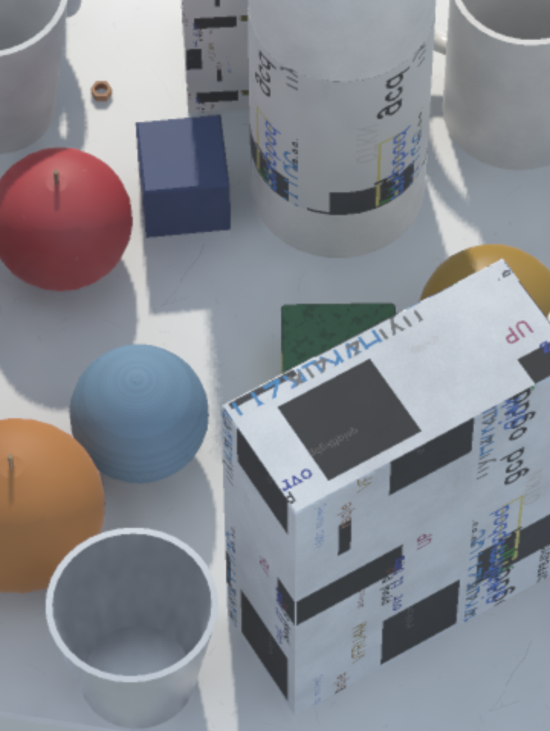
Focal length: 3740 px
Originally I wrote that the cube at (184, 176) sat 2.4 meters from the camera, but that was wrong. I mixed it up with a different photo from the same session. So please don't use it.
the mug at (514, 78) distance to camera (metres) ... 1.82
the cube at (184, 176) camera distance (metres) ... 1.84
